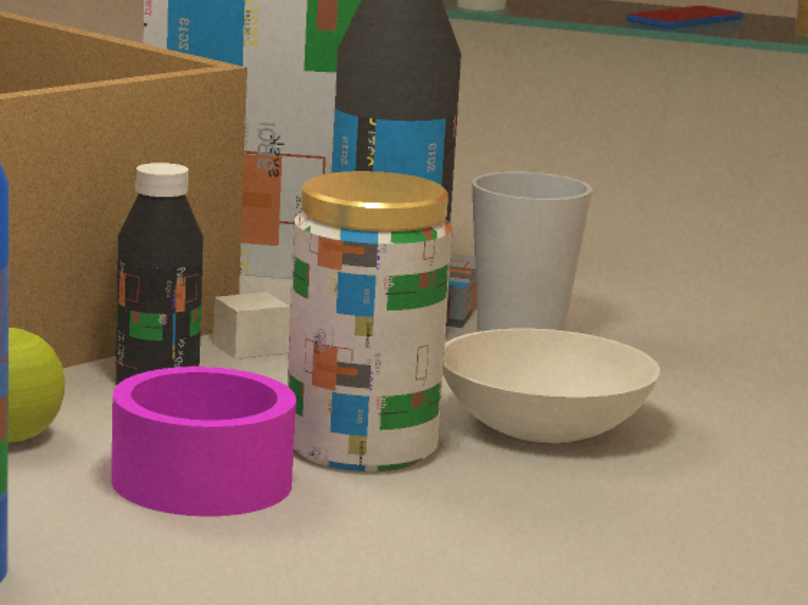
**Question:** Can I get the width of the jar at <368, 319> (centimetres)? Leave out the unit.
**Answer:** 8.1

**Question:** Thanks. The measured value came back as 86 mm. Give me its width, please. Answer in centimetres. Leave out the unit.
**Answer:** 8.6

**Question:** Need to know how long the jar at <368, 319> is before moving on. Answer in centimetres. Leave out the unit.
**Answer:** 17

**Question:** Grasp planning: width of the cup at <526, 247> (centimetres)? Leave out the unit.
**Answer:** 6.8

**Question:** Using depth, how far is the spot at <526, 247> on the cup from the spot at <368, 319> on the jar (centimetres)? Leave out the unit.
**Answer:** 24.8

